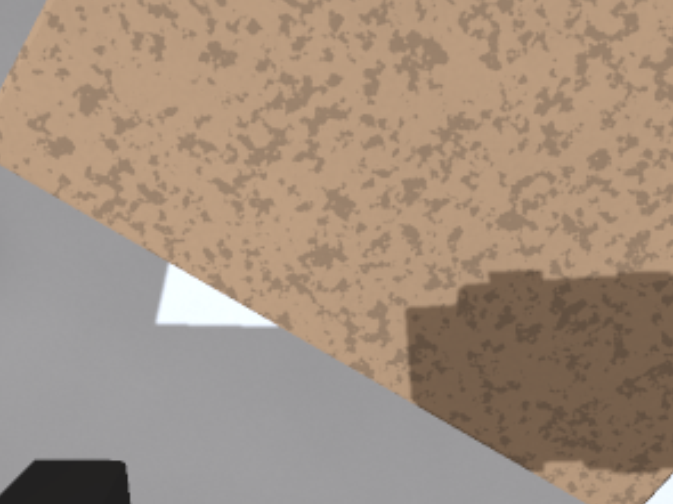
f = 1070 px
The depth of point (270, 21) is 12.1cm.
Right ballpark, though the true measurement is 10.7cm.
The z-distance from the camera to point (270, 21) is 10.7cm.
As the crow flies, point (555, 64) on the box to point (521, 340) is 3.1cm.
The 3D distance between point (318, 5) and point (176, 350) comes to 6.3cm.
